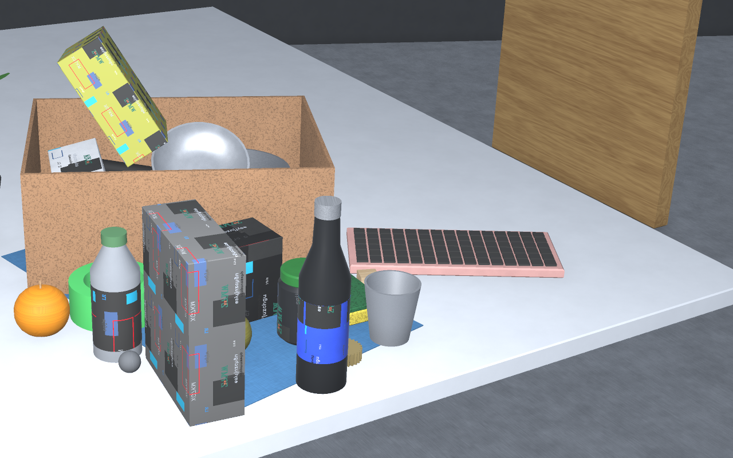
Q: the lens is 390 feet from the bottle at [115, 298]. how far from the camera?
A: It looks closer to 4.9 feet, so I'd double-check that 390 feet.
